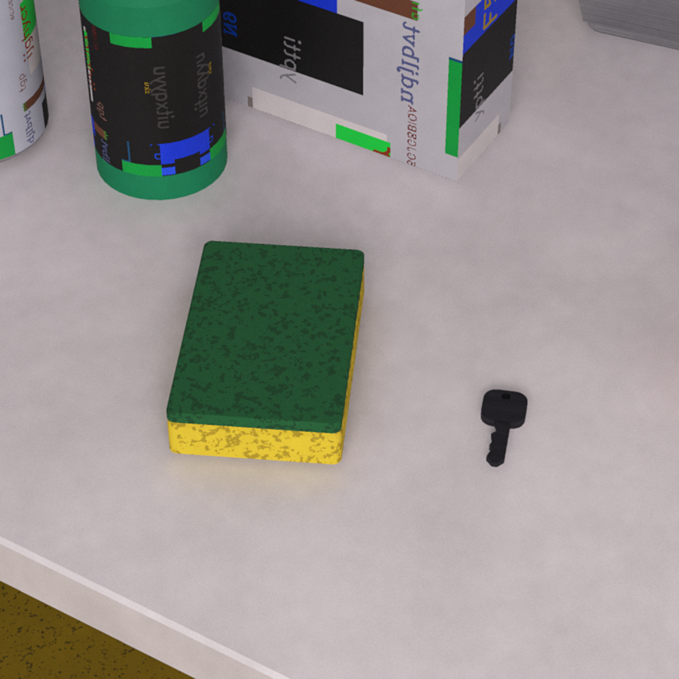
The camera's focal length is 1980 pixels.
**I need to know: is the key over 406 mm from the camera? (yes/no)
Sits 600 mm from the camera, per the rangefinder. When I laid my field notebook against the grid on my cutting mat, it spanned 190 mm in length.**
Yes

